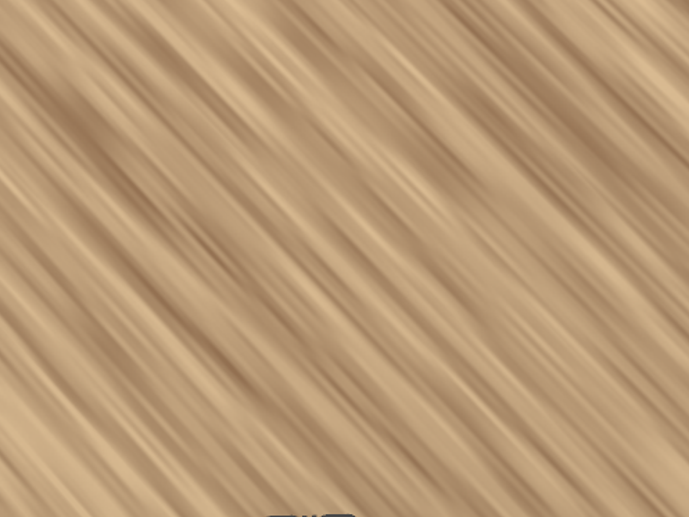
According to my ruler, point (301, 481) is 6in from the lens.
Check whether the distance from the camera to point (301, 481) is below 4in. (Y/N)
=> N
